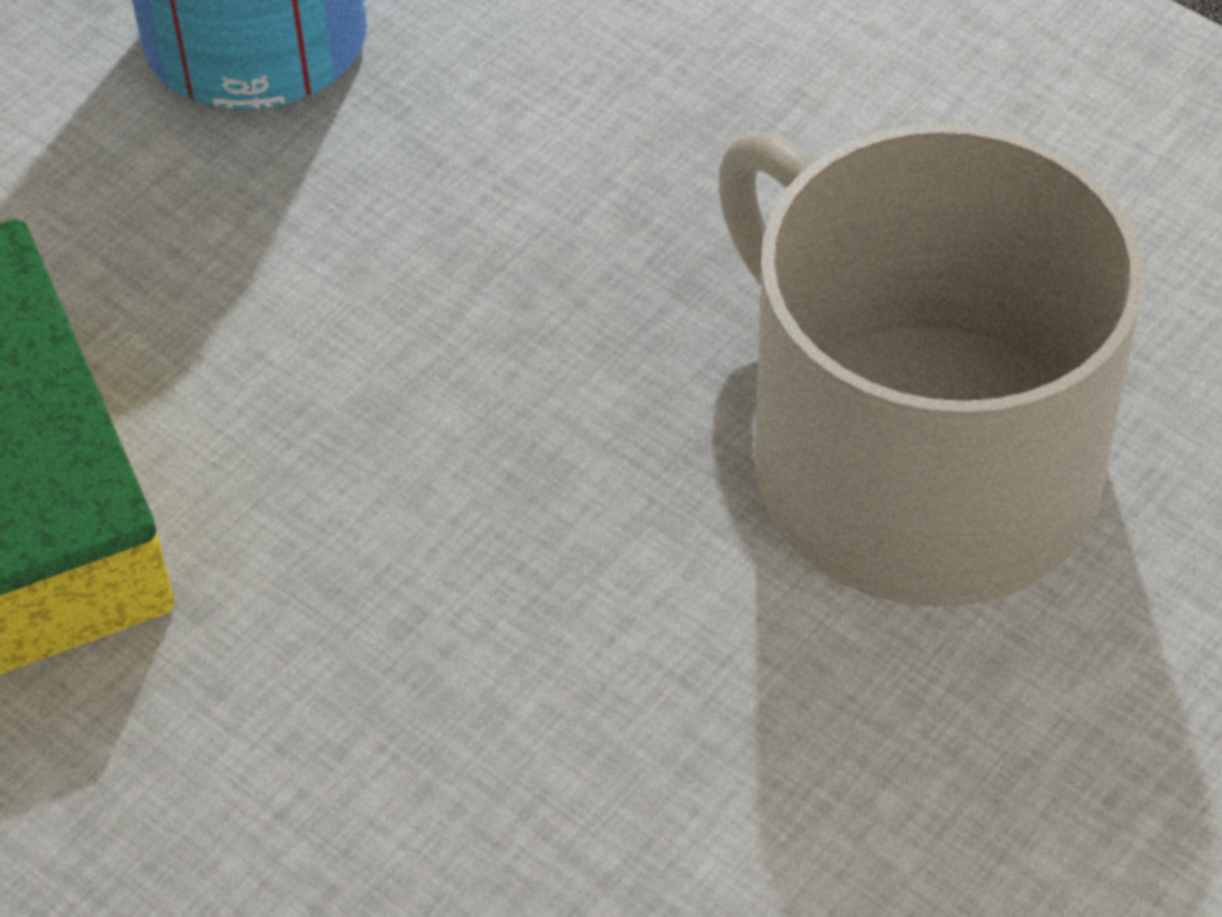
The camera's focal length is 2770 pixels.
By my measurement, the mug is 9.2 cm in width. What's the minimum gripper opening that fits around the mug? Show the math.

True span = 9.2 cm (as stated)
Answer: 9.2 cm
